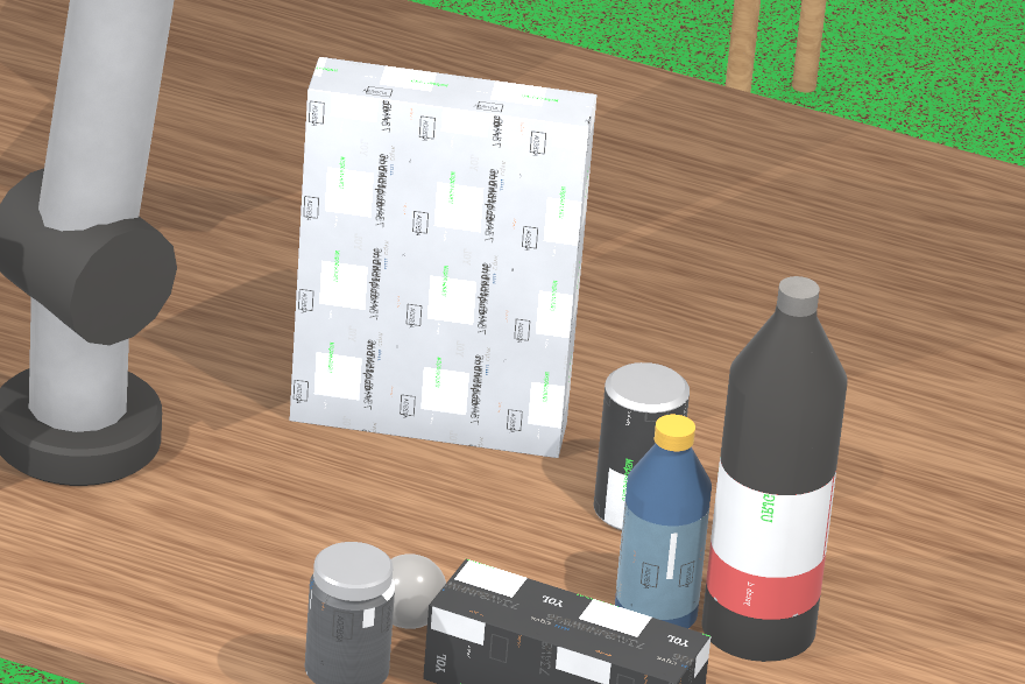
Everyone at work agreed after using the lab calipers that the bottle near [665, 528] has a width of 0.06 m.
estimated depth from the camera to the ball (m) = 3.76
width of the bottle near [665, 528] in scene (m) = 0.06
